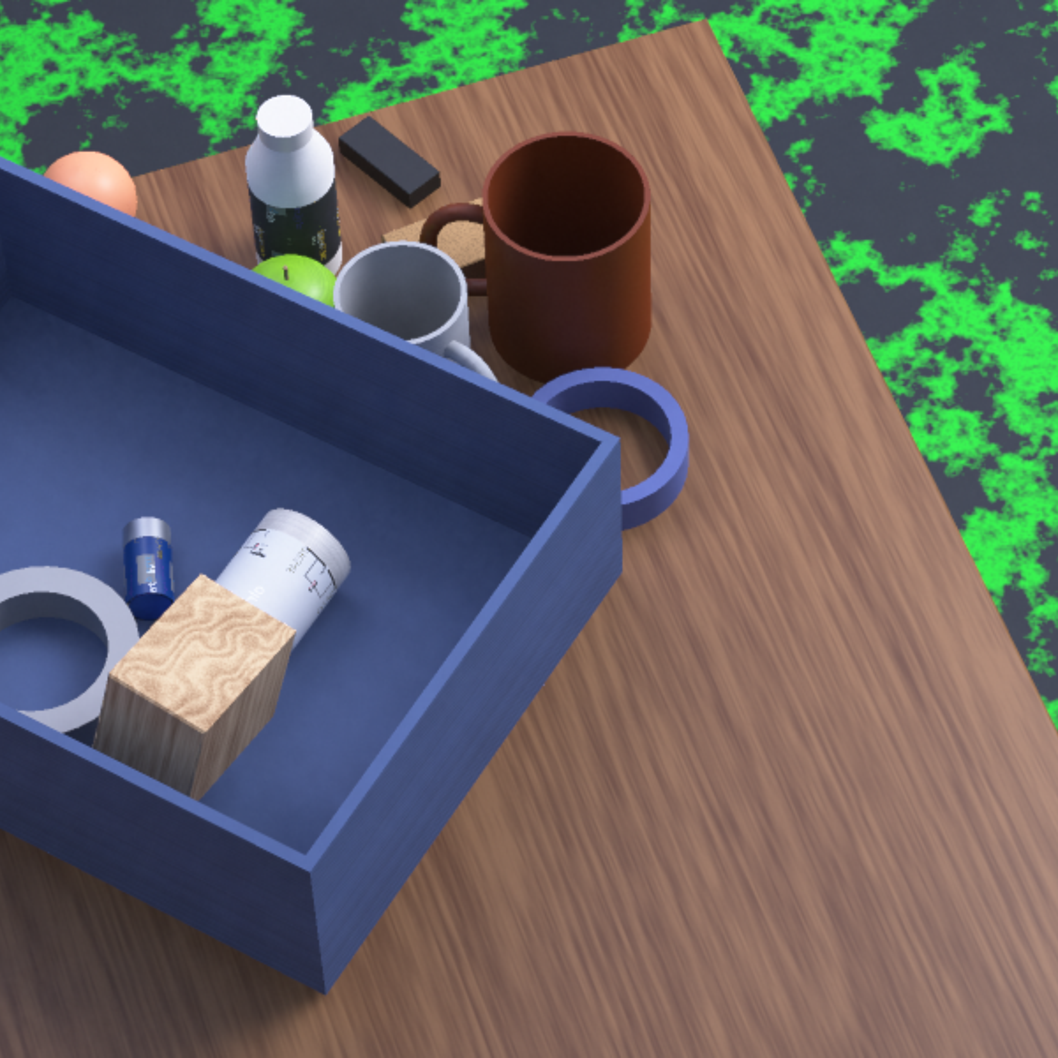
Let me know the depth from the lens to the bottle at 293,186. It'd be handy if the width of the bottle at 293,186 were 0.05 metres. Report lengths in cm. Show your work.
Actual span ≈ 4.7 cm
Opposite edges: (250, 191), (334, 182)
Span in pixels = √((334 - 250)² + (191 - 182)²) = 84 px
Focal length ≈ 4490 px
Distance = focal length · actual span / span in pixels = 4490 · 4.7 / 84 = 251.2 cm
